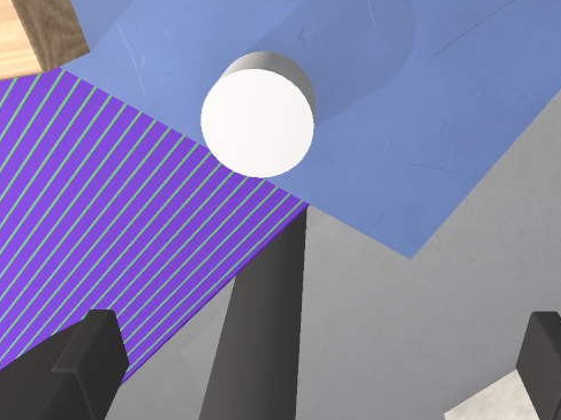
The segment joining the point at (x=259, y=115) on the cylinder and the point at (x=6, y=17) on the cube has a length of 0.105 m.
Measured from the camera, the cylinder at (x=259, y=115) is 0.211 m away.
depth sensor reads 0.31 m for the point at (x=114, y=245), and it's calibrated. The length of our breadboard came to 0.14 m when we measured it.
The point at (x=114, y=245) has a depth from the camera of 0.31 m.
